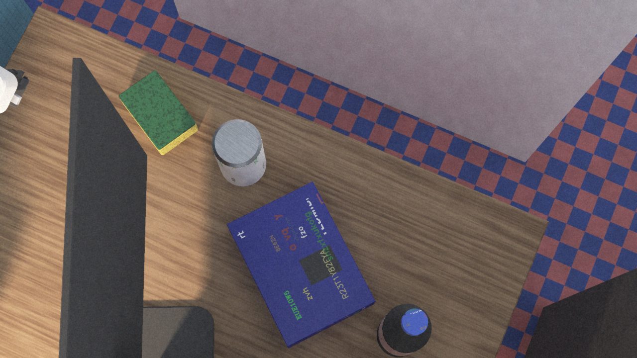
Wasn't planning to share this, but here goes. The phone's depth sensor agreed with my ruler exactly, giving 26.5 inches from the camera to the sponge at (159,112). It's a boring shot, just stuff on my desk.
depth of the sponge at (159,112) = 26.5 inches
